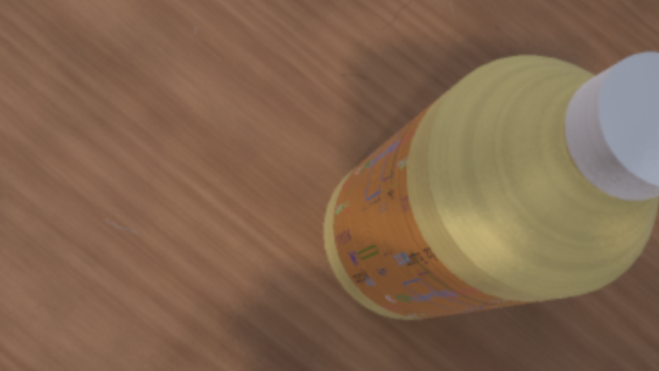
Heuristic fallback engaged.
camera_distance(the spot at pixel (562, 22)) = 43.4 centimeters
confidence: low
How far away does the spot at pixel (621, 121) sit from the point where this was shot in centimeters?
17

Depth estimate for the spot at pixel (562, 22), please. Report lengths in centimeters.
36.4

